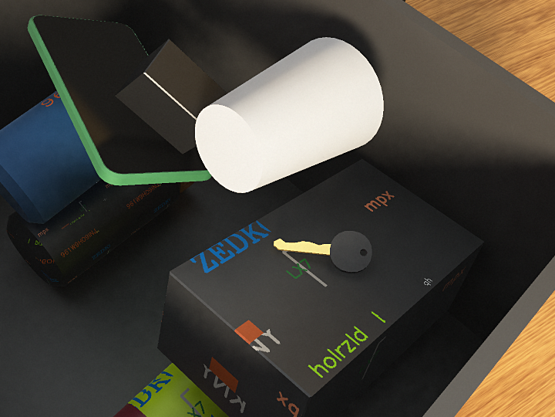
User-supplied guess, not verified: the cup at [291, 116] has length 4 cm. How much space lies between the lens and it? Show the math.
Real size ≈ 10.3 cm
Opposite edges: (209, 173), (373, 70)
Apparent size = sqrt((373 - 209)^2 + (173 - 70)^2) = 194 px
Focal length ≈ 730 px
Depth = focal length * real size / apparent size = 730 * 10.3 / 194 = 38.8 cm
